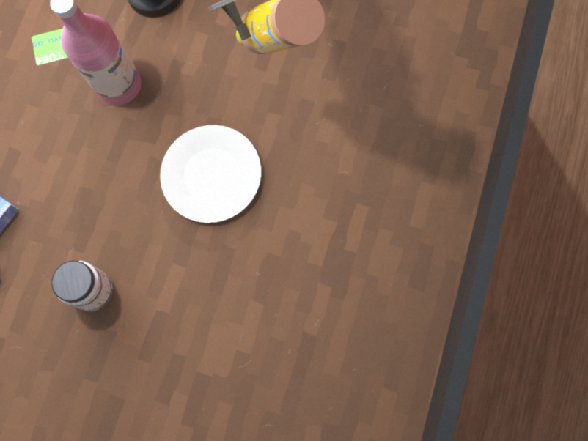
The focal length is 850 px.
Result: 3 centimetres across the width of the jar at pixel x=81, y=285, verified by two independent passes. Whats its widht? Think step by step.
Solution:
True size = 3.0 cm (from the question)
There's nothing to calculate: the width is 3.0 cm.
